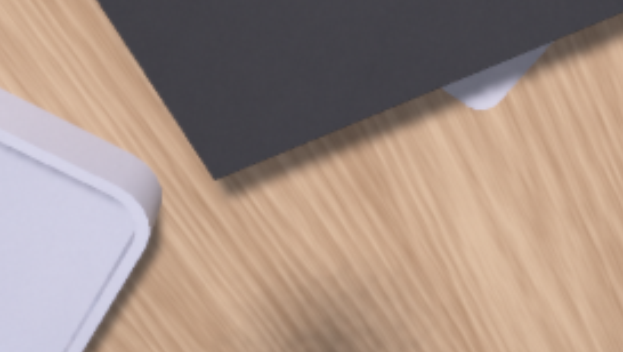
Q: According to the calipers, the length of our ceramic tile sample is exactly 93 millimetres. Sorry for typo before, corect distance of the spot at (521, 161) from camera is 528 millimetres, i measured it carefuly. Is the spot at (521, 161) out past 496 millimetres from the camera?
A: yes
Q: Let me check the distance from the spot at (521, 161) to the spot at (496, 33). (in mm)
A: around 124 millimetres
